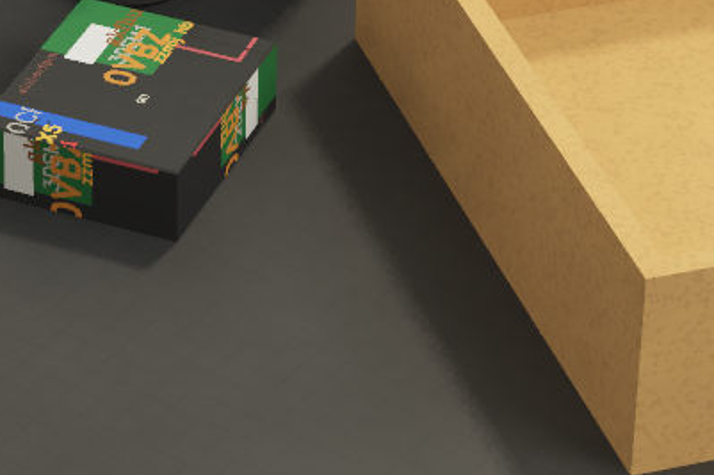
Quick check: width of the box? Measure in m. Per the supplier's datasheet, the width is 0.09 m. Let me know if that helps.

0.09

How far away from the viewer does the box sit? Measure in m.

1.55

